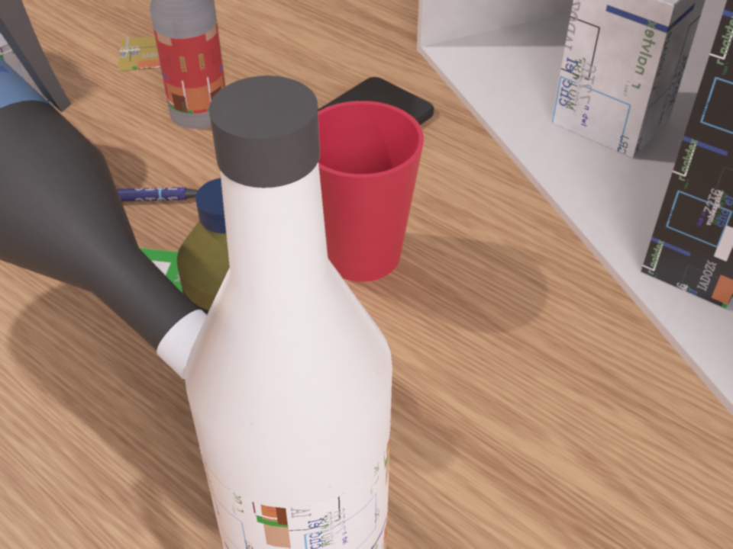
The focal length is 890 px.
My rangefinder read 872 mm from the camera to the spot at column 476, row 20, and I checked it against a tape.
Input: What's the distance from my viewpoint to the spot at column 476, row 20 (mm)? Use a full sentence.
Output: The distance between the lens and the spot at column 476, row 20 is 872 mm.
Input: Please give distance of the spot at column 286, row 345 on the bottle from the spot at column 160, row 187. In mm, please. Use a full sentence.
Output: As the crow flies, the spot at column 286, row 345 on the bottle to the spot at column 160, row 187 is 442 mm.
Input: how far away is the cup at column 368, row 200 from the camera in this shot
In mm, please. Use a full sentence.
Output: The z-distance from the camera to the cup at column 368, row 200 is 586 mm.
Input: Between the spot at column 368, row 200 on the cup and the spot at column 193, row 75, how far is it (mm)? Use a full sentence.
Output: The spot at column 368, row 200 on the cup and the spot at column 193, row 75 are 248 mm apart.
